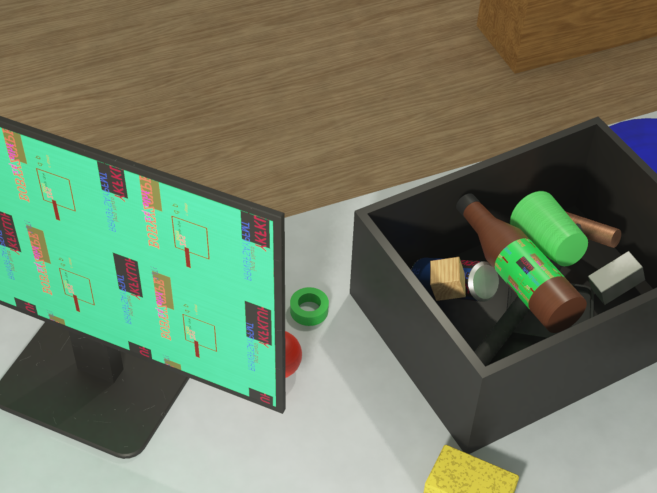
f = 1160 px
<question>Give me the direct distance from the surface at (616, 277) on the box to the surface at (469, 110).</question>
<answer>1.51 meters</answer>
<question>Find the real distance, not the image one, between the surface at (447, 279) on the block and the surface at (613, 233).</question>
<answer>0.28 meters</answer>
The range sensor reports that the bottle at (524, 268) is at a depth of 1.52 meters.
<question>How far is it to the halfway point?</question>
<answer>0.76 meters</answer>
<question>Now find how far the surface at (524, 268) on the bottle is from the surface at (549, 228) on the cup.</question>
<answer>0.07 meters</answer>
